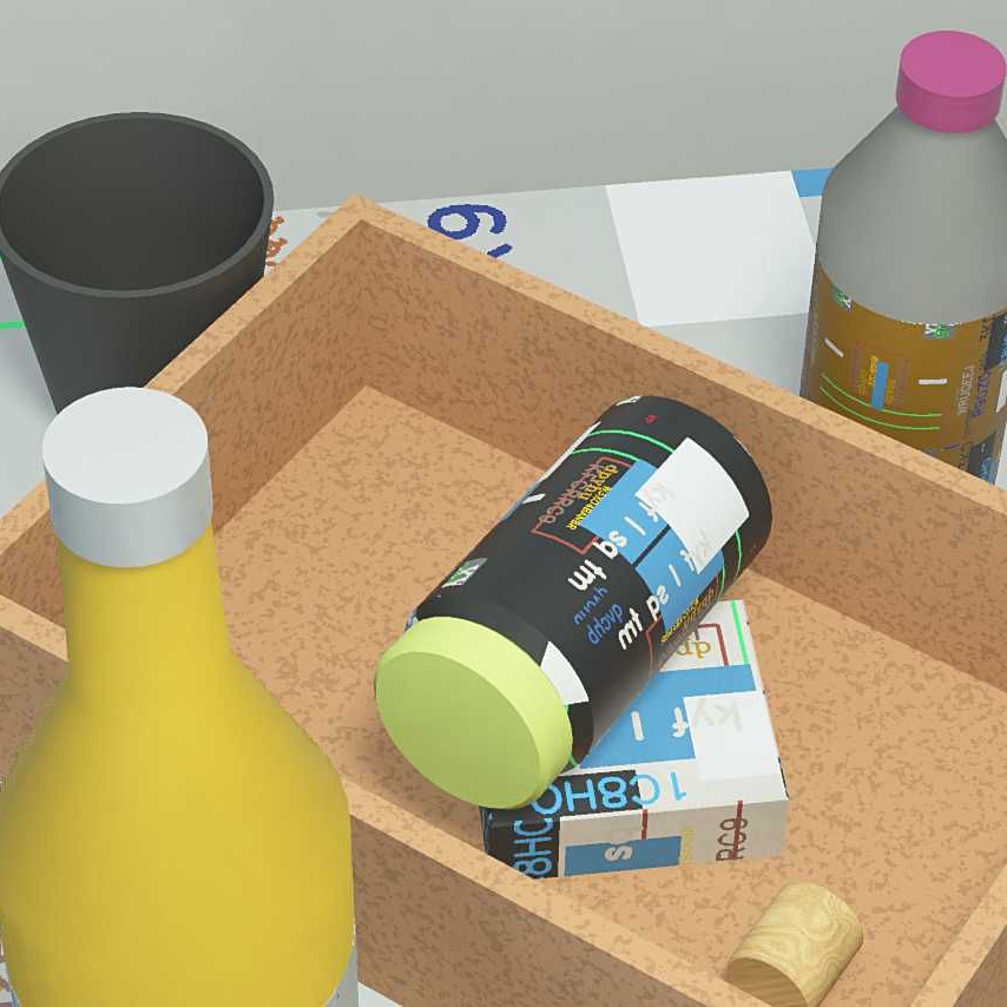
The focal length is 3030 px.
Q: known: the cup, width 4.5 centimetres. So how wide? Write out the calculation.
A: Real span = 4.5 cm, as given
There's nothing to calculate: the width is 4.5 cm.
